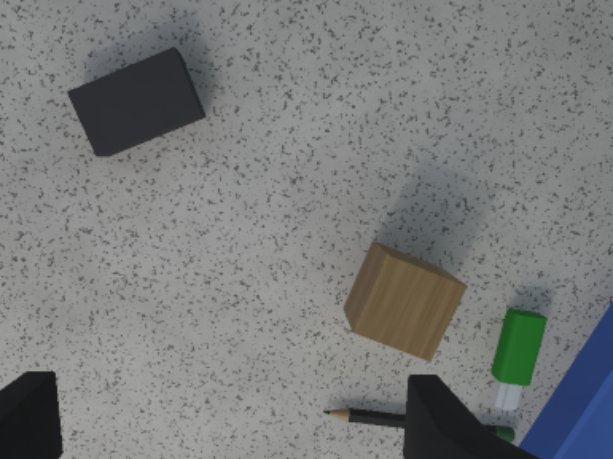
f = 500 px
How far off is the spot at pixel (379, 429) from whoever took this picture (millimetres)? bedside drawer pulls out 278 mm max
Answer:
Looks like 270 mm.
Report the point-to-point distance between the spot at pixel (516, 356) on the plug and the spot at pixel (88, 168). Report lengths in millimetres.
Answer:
It's about 234 mm.
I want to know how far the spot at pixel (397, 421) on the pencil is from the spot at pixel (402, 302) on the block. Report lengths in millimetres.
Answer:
82 mm or so.
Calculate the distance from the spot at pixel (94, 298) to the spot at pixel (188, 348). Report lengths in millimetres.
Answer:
I'd say 55 mm.
